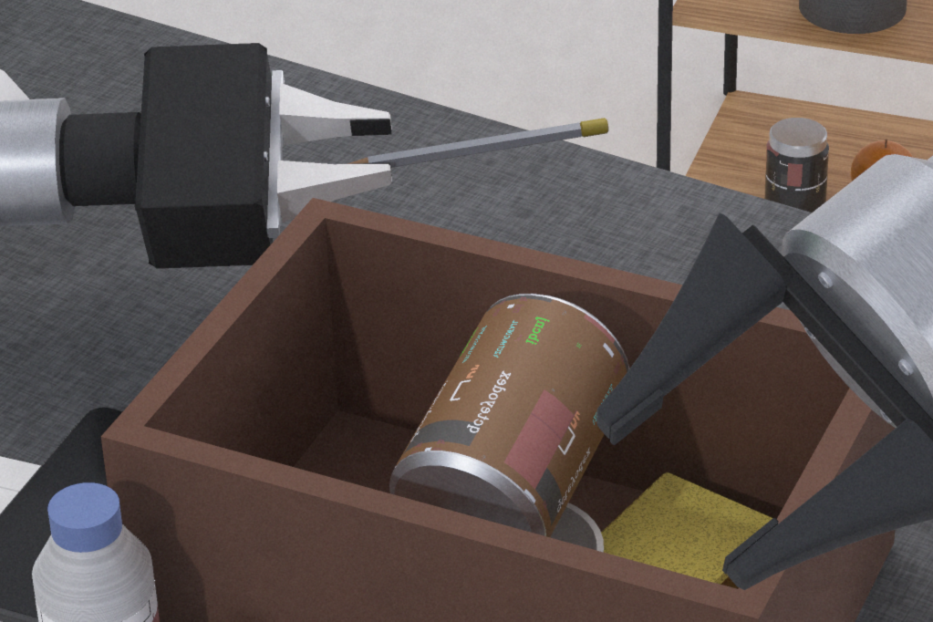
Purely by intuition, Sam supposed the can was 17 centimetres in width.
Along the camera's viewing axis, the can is 121.6 centimetres out.
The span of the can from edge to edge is 7.2 centimetres.
